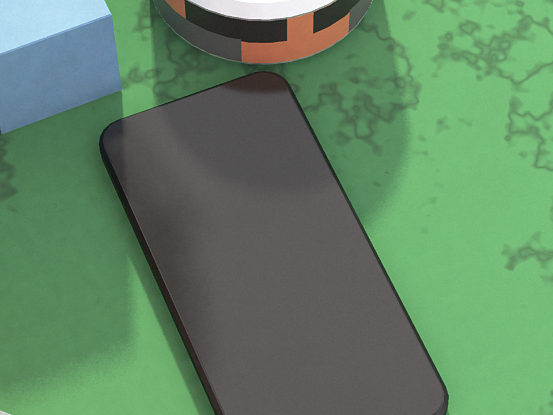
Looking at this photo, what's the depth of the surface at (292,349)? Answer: The depth is 587 mm.
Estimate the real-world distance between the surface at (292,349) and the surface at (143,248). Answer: Approximately 63 mm.
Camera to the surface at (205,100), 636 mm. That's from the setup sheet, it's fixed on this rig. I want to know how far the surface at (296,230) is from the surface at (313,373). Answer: 53 mm
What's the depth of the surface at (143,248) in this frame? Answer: The depth is 609 mm.
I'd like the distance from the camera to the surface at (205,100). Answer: From what you told me, 636 mm.
